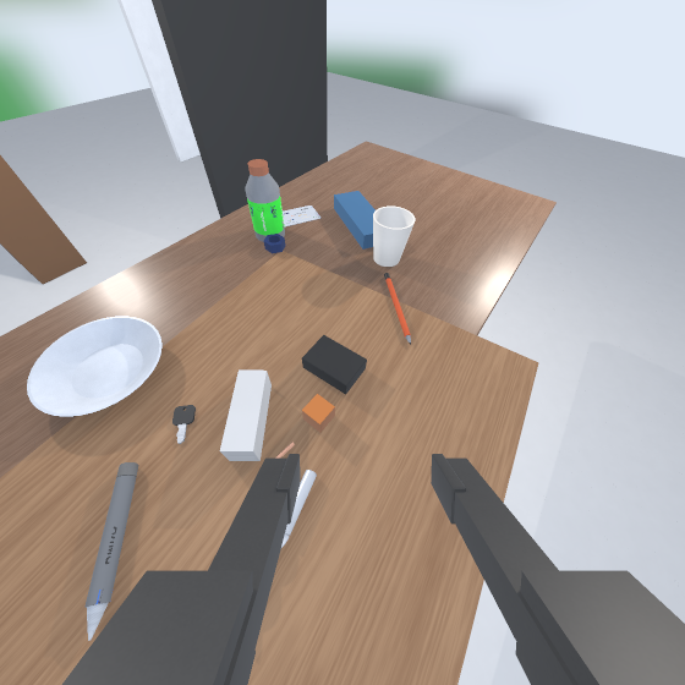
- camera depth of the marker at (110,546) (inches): 10
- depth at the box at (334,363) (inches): 14
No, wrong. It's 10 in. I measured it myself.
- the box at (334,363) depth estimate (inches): 10
